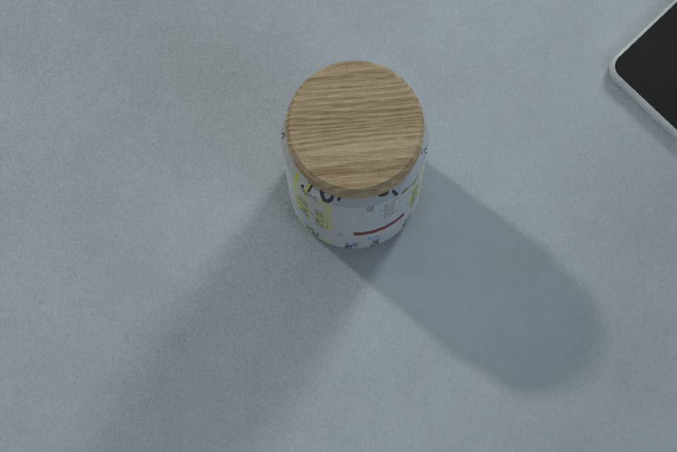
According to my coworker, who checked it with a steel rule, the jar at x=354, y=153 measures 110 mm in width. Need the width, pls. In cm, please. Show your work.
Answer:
Real span ≈ 11.0 cm (as stated)
There's nothing to calculate: the width is 11.0 cm.
